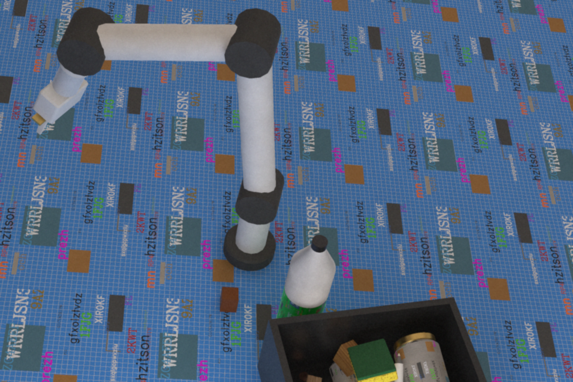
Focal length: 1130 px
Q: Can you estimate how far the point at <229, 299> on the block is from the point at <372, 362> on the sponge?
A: around 1.2 ft
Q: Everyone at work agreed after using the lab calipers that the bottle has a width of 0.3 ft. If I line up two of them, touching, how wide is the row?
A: 0.6 ft
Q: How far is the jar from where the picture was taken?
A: around 7.4 ft
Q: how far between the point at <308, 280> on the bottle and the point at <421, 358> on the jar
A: around 0.9 ft
